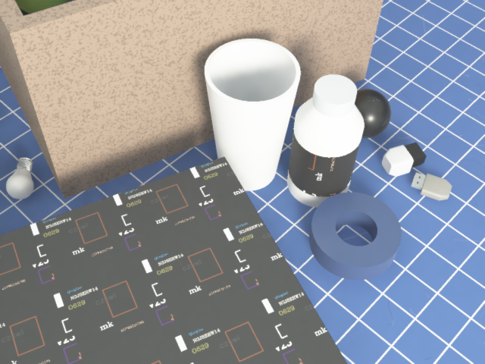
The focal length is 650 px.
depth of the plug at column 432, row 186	53.4 cm
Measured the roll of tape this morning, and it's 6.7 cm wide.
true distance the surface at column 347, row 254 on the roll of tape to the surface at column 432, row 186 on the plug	10.9 cm
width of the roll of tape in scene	6.7 cm
